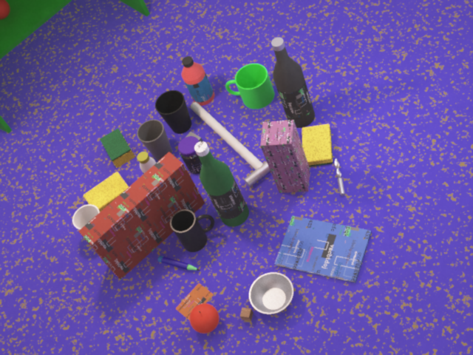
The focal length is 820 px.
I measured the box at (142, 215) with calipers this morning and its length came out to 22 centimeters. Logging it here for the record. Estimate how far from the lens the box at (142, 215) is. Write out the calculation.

Physical size: about 22.0 cm, as given
Endpoints: (99, 255), (189, 176)
Apparent size = sqrt((189 - 99)^2 + (255 - 176)^2) = 120 px
Depth = focal length * physical size / apparent size = 820 * 22.0 / 120 = 150.3 cm
